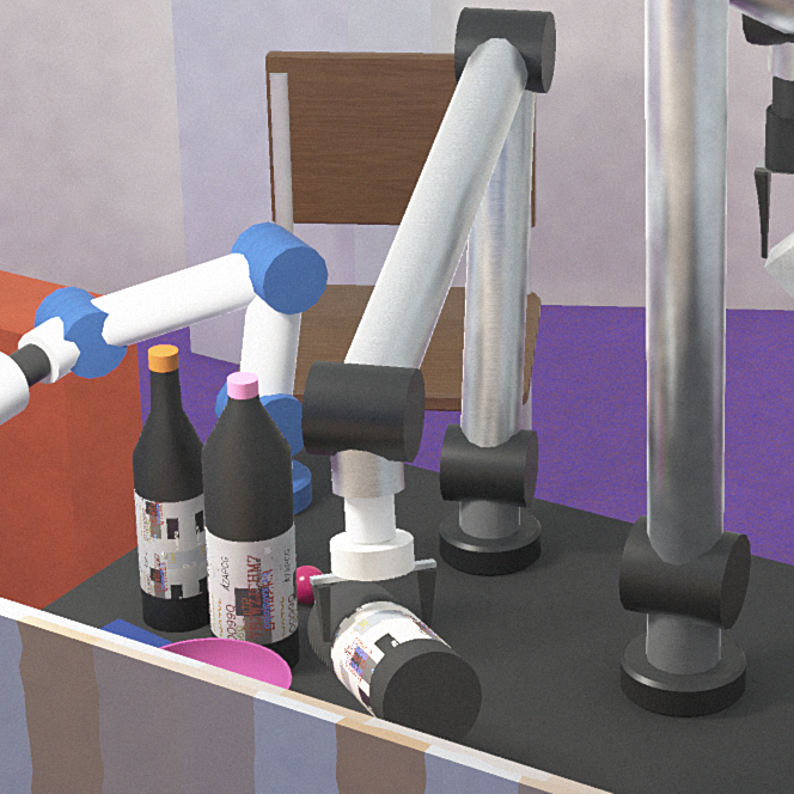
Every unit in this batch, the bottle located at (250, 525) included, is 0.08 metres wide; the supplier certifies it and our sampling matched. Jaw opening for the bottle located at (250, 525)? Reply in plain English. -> The width of the bottle located at (250, 525) is 0.08 metres.
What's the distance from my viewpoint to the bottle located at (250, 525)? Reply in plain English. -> The z-distance from the camera to the bottle located at (250, 525) is 2.39 metres.
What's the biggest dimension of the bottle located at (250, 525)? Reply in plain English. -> Along its longest axis, the bottle located at (250, 525) measures 0.25 metres.
